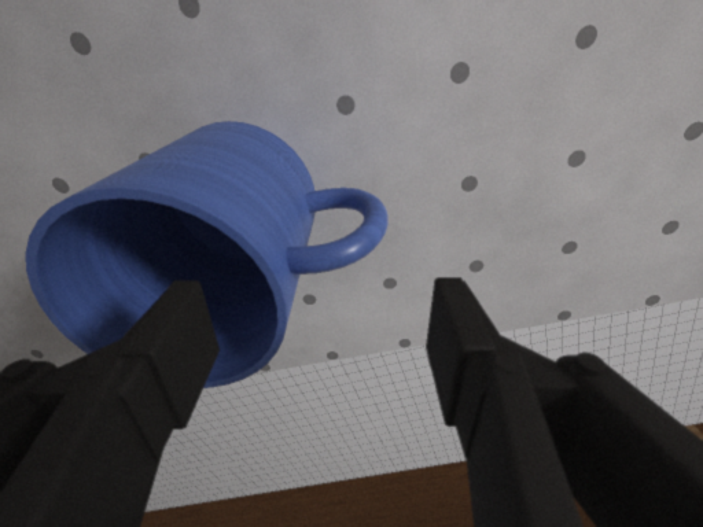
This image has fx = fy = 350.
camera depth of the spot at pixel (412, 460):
337 mm
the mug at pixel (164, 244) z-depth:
179 mm
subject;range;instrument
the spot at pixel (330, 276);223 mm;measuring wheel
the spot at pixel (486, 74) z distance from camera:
161 mm
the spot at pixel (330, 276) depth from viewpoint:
223 mm
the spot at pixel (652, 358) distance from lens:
259 mm
